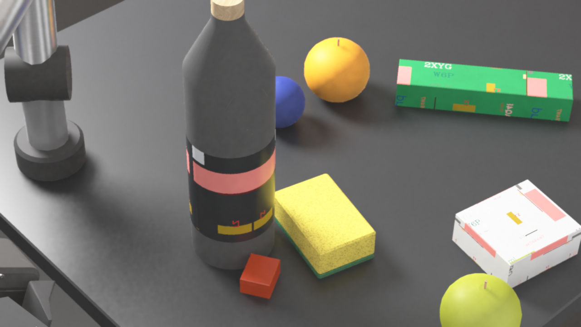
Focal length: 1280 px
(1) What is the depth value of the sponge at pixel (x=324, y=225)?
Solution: About 1.33 m from the camera.
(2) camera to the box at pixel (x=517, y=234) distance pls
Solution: That's 1.32 m.
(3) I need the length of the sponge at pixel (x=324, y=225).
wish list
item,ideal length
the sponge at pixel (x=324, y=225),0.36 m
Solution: I'd put the sponge at pixel (x=324, y=225) at 0.11 m.
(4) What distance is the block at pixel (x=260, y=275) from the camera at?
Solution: Roughly 1.3 m from the viewpoint.
